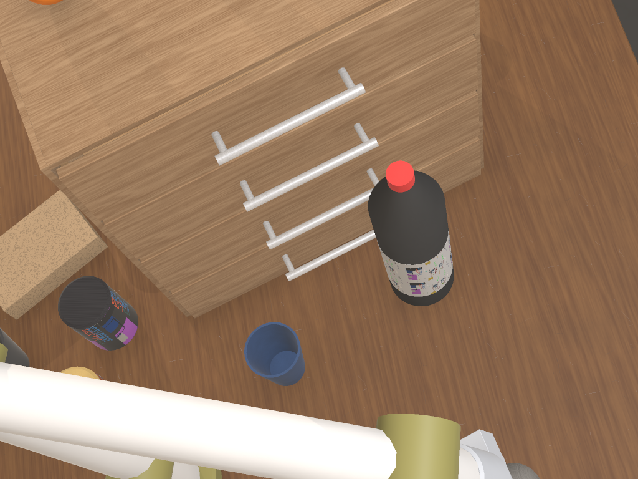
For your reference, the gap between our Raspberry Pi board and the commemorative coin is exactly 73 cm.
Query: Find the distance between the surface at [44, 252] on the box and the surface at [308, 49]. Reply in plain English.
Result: approx 61.9 cm
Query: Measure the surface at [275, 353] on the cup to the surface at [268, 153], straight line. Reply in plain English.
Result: Roughly 34.2 cm in a straight line.
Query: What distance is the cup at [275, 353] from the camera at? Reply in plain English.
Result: I'd estimate 123.7 cm.
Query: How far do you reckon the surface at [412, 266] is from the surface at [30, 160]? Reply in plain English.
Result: Looks like 68.2 cm.
